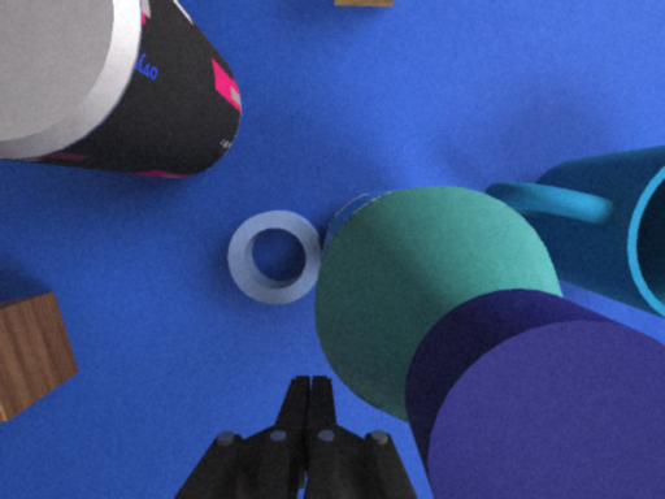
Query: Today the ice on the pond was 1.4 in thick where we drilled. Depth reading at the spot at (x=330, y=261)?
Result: I'd say 3.4 in.
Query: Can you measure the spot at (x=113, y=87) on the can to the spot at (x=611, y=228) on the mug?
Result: Close to 6.6 in.
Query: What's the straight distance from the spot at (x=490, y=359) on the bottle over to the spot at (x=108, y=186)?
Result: I get 8.7 in.
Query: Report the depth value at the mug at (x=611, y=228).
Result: 5.4 in from the camera.
